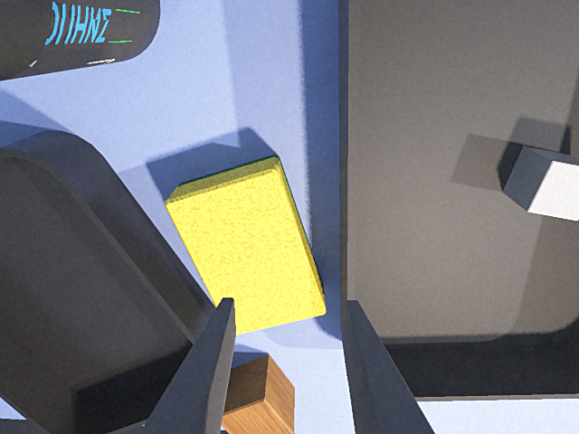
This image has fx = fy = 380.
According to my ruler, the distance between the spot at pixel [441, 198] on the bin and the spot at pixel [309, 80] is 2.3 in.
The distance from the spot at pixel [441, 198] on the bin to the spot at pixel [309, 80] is 2.3 in.
